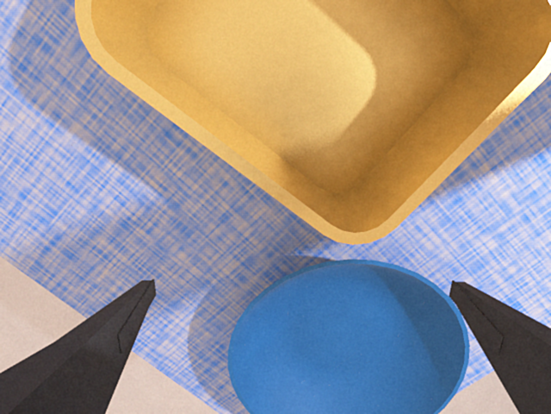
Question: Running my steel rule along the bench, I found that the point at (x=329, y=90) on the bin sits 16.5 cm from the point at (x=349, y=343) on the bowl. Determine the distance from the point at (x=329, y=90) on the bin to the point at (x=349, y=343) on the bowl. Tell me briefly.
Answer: 16.5 cm, going by the figure you gave.

